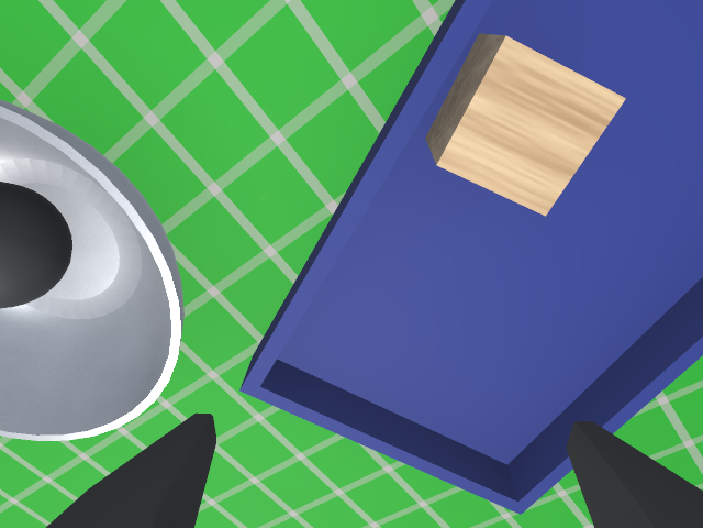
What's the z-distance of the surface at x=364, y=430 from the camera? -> Approximately 7.8 in.
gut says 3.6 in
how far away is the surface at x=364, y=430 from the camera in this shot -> Roughly 7.8 in from the viewpoint.
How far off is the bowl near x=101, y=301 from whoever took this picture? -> About 7.7 in from the camera.
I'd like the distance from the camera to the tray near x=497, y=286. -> Somewhere near 7.3 in.
